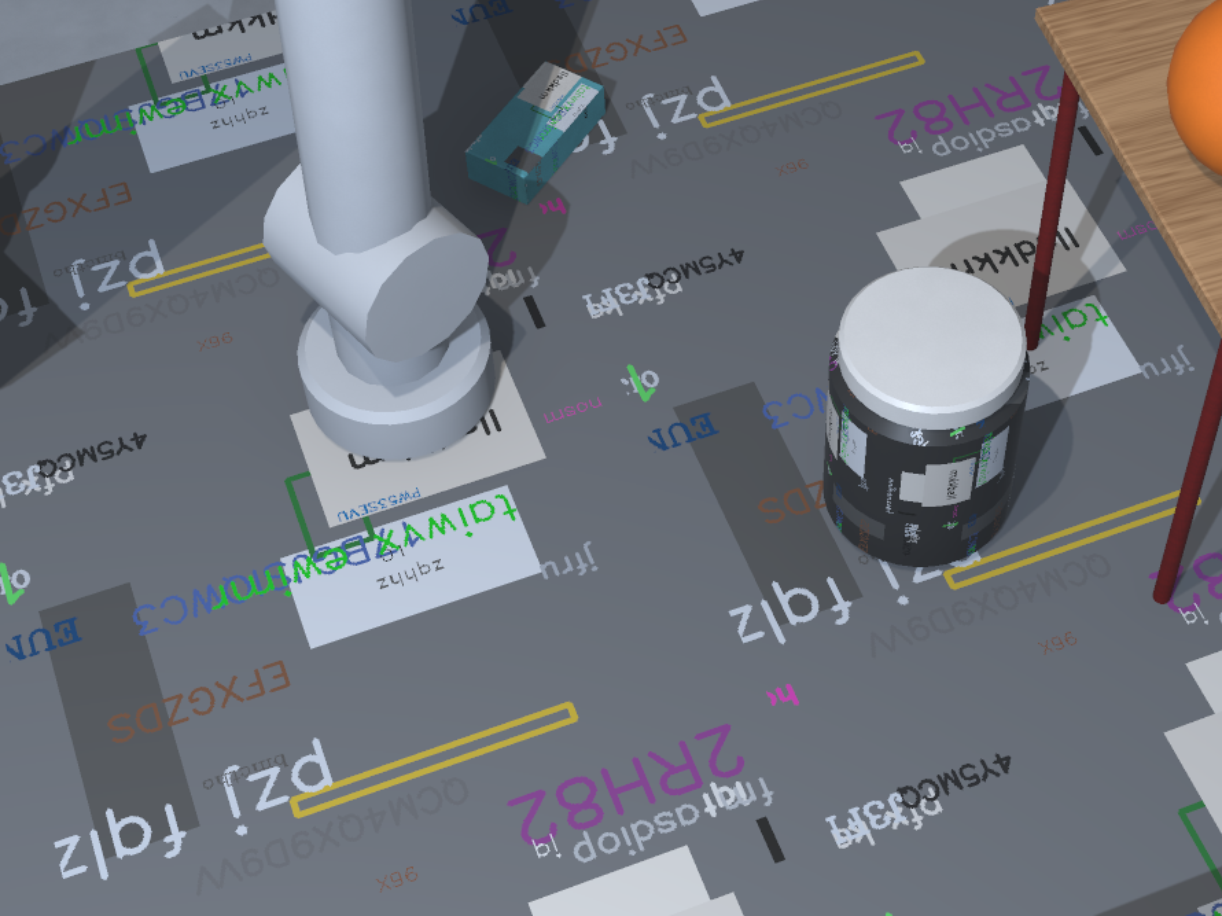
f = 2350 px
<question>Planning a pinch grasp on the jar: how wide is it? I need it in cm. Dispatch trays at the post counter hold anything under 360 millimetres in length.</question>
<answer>I'd put it at 8 cm.</answer>
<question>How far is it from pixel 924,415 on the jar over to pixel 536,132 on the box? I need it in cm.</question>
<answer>Roughly 31.3 cm in a straight line.</answer>
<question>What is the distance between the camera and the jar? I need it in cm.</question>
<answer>Depth: 94.7 cm.</answer>
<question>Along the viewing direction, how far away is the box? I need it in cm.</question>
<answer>Around 116.8 cm.</answer>
